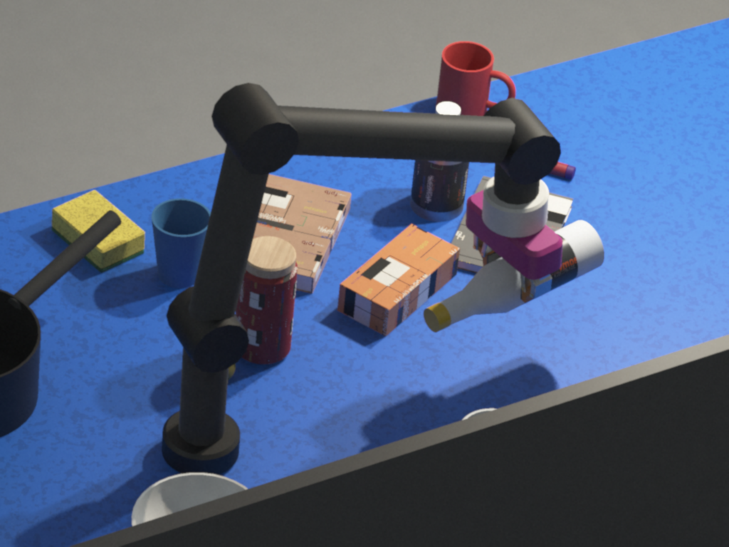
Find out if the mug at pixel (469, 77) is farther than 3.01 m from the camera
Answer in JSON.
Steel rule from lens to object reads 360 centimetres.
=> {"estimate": true}
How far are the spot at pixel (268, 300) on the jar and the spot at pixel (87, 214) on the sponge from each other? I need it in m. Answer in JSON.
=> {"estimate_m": 0.3}
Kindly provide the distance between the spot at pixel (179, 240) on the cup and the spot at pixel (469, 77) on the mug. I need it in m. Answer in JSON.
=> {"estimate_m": 0.49}
